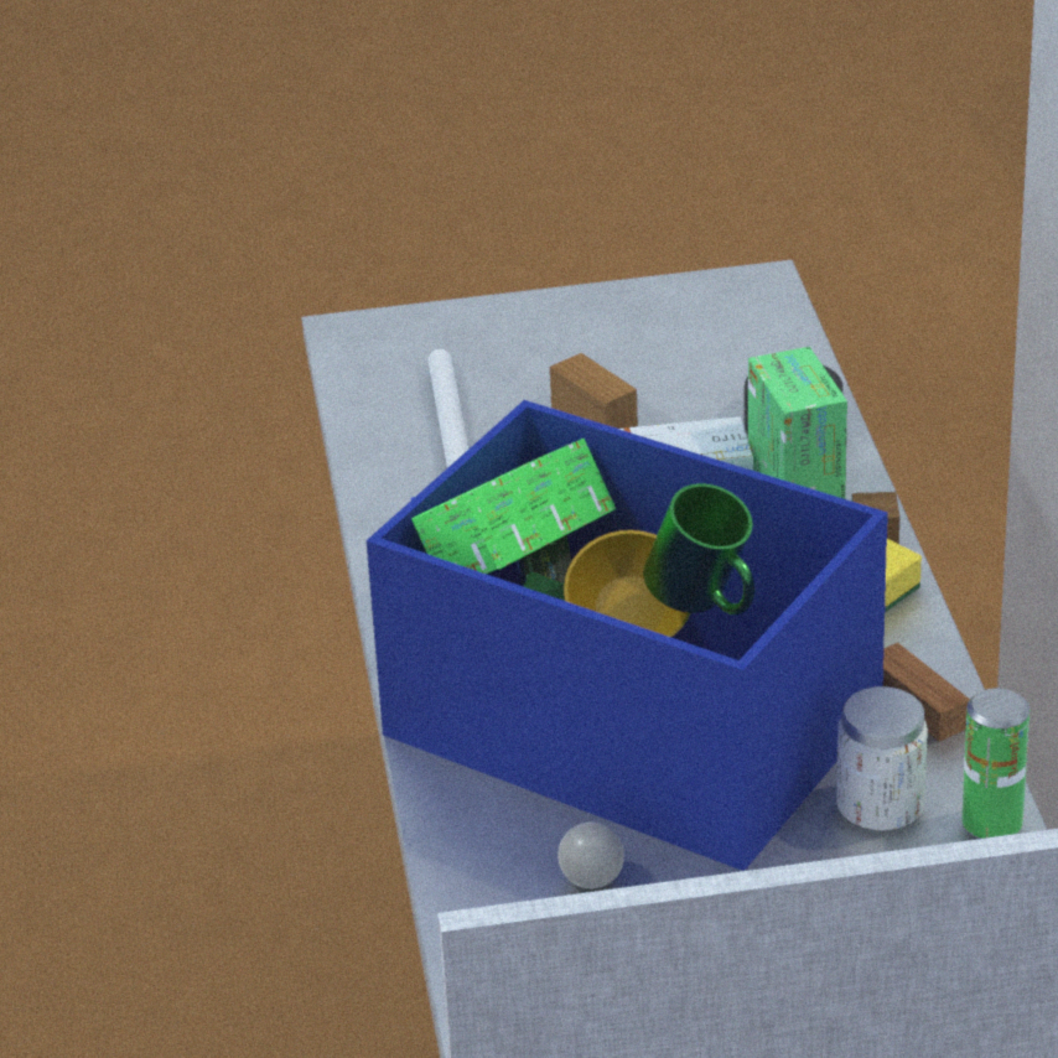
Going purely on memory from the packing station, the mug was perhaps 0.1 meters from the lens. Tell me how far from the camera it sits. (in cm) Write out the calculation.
Actual span ≈ 8.3 cm
Endpoints: (651, 549), (742, 549)
Span in the image = 742 - 651 = 91 px
Focal length ≈ 3200 px
Depth = focal length · actual span / span in the image = 3200 · 8.3 / 91 = 291.9 cm
